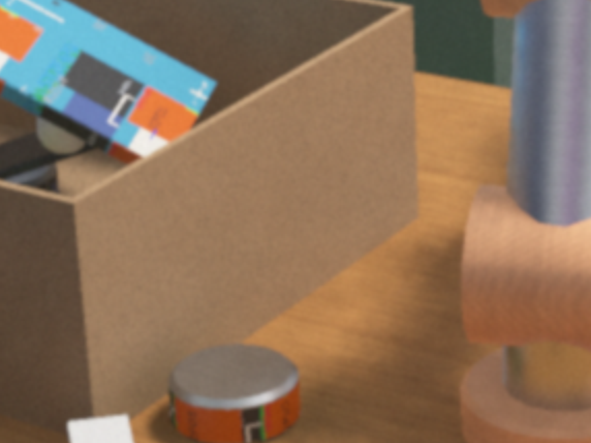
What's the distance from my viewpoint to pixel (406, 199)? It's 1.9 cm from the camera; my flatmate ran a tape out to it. Roughly 1.86 meters. The 1.9 cm figure must have the wrong number or unit.
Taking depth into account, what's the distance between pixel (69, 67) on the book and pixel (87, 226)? Straight line: 0.3 meters.
